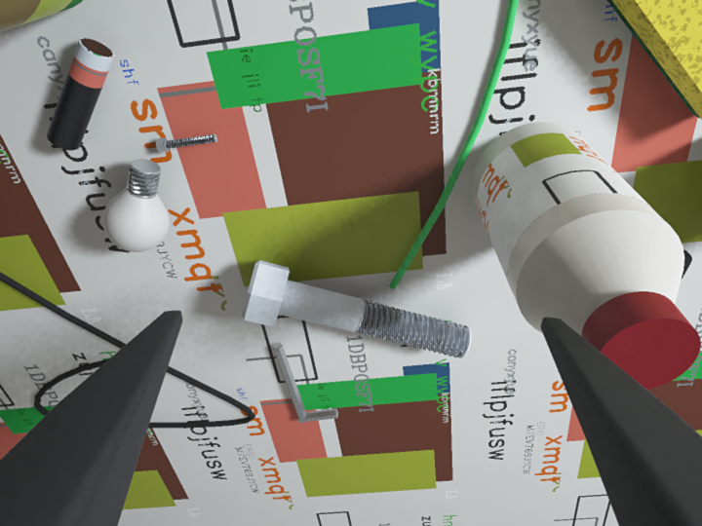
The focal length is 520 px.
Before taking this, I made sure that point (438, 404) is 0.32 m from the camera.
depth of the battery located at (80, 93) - 0.203 m
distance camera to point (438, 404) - 0.32 m
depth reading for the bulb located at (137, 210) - 0.221 m
